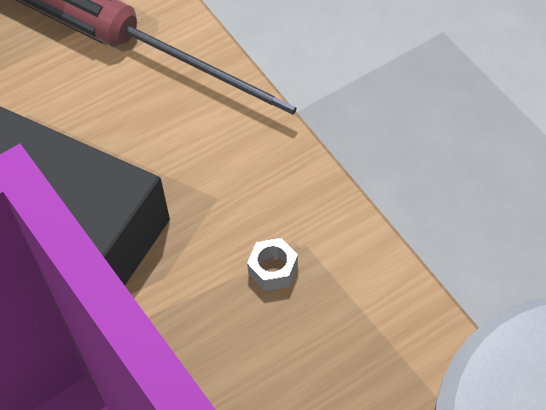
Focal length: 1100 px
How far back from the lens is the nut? 40.5 centimetres
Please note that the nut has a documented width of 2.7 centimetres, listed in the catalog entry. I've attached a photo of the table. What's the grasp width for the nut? 2.7 centimetres
